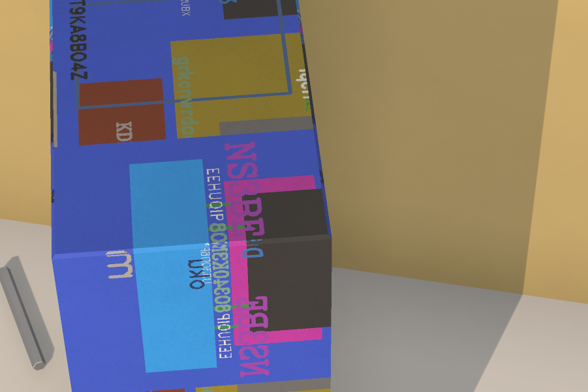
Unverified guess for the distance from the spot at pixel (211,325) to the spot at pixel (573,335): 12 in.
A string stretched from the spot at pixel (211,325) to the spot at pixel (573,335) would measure 10 in.
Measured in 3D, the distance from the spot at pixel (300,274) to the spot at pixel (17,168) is 11 in.
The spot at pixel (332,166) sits 26 in from the camera.
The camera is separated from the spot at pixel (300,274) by 18 in.
